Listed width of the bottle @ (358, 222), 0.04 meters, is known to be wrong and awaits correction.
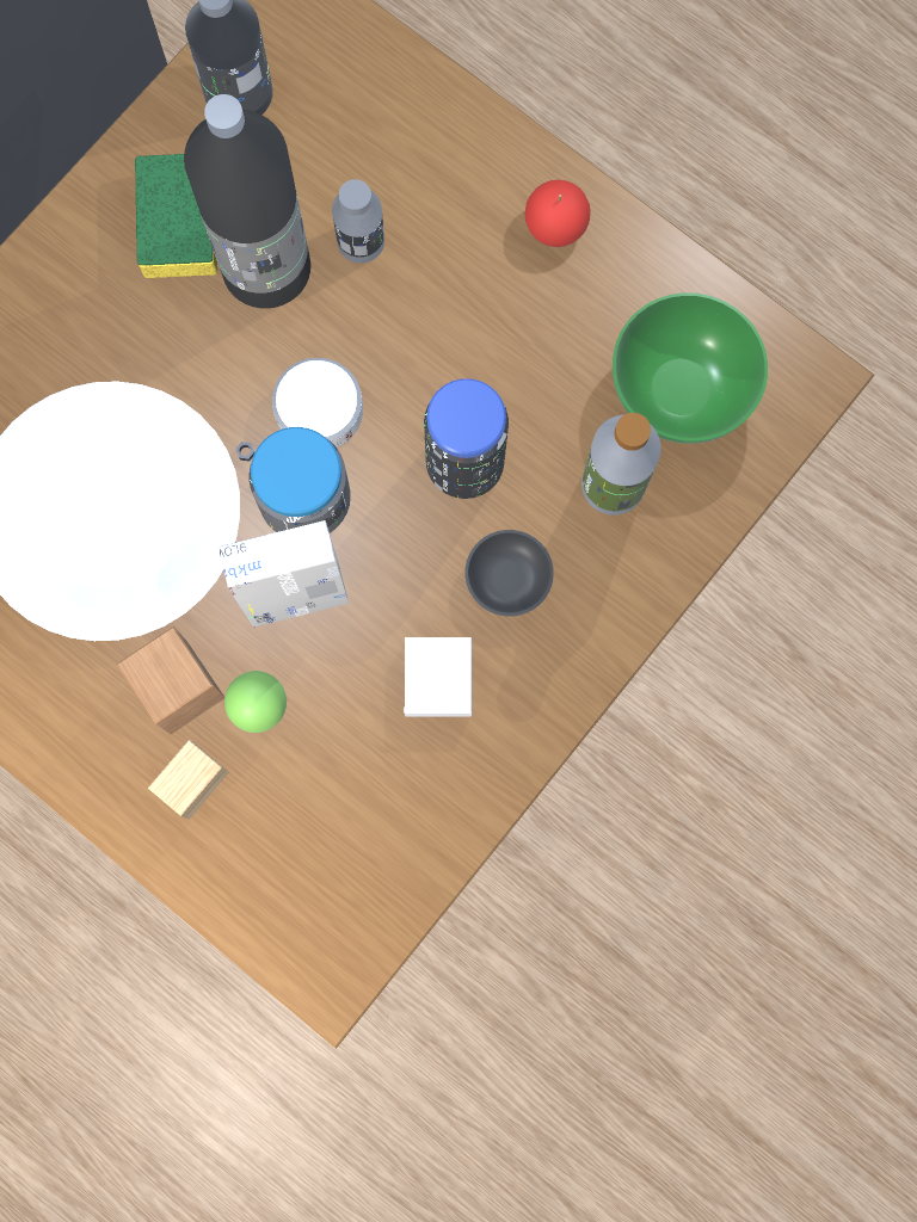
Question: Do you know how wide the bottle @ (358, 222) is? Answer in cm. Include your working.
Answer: Depth: about 154.4 cm
Endpoints: (334, 223), (382, 218)
Size in the image = sqrt((382 - 334)^2 + (223 - 218)^2) = 48 px
Focal length: about 1640 px
Real size = depth * size in the image / focal length = 154.4 * 48 / 1640 = 4.5 cm
